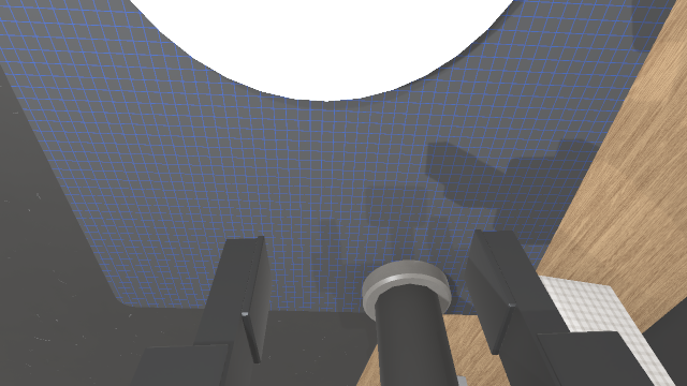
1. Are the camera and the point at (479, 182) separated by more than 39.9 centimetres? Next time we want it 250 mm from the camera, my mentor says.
no
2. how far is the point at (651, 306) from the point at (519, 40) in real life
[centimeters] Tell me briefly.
About 200.4 centimetres, straight-line.
